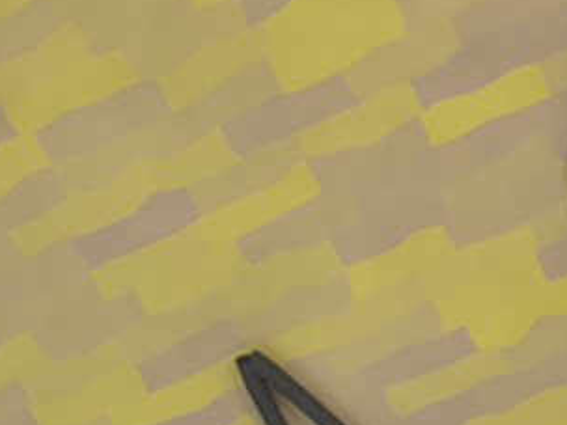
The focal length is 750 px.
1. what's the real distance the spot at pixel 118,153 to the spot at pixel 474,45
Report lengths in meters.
0.116
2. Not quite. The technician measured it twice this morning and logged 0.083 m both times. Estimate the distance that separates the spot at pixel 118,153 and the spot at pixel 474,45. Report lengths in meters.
0.083
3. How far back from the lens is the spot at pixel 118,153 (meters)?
0.172
